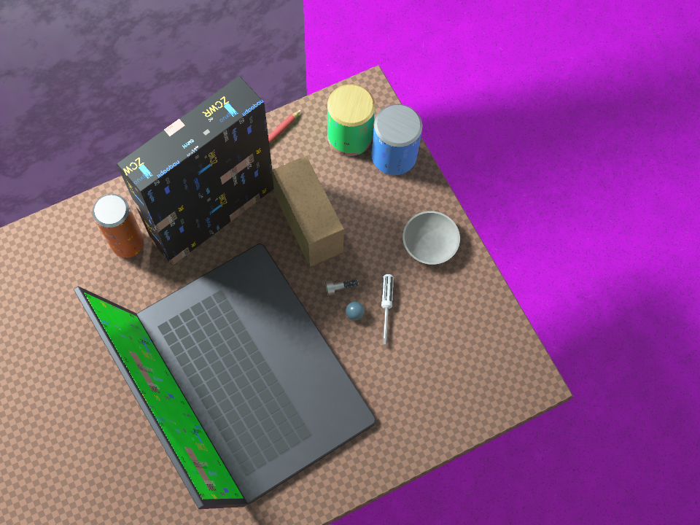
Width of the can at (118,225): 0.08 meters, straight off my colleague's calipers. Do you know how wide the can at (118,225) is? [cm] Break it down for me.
Physical size = 8.0 cm (given)
No estimate is needed, so the answer is 8.0 cm.
